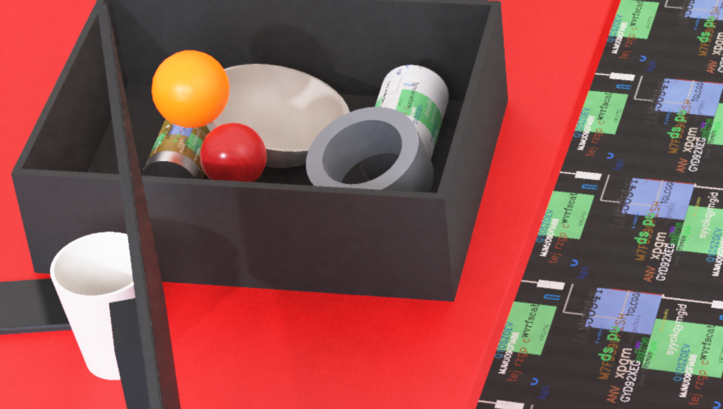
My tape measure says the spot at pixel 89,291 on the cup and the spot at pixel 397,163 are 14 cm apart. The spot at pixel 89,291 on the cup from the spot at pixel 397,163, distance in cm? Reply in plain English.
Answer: Straight line: 14 cm.
